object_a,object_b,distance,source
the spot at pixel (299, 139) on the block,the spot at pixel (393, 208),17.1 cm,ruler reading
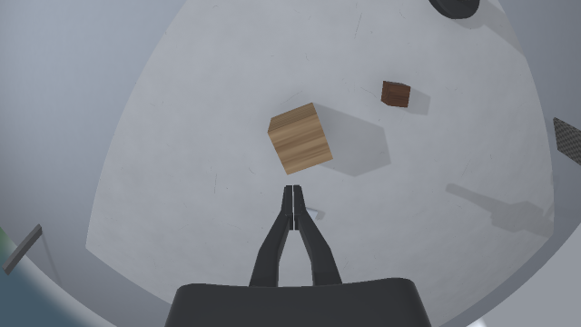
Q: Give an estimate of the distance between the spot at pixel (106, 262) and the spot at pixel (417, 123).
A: around 58.1 cm
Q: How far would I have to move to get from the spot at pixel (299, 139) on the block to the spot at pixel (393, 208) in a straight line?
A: 17.1 cm
